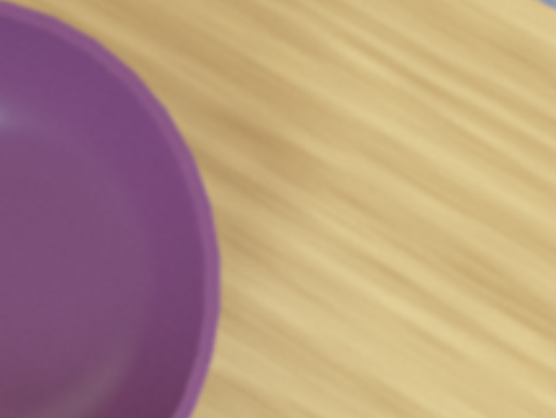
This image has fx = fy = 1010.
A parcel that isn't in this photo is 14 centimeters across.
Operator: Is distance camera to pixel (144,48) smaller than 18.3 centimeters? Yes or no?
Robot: No
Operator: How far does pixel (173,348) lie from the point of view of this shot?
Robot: 21 centimeters
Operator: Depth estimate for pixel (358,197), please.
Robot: 22 centimeters
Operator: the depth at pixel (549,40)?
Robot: 21.4 centimeters
